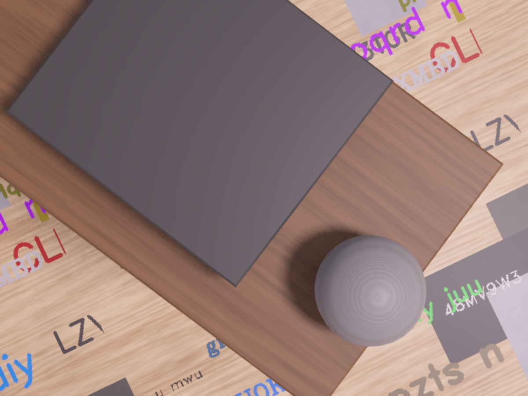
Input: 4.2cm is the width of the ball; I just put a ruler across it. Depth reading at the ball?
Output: About 27.1cm
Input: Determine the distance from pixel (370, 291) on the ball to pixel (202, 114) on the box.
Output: About 9.3cm
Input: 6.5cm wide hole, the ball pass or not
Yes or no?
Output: Yes
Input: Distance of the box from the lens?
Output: About 28.7cm
